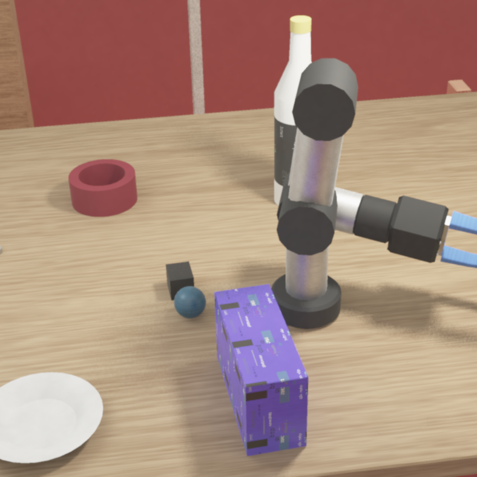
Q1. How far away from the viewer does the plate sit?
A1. 1028 mm

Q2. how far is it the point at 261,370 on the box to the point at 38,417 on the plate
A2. 279 mm

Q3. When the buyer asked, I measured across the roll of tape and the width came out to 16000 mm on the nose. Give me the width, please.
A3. That 16000 mm doesn't fit this picture. I'd estimate 105 mm.

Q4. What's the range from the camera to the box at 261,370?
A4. 938 mm

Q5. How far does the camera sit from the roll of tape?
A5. 1392 mm

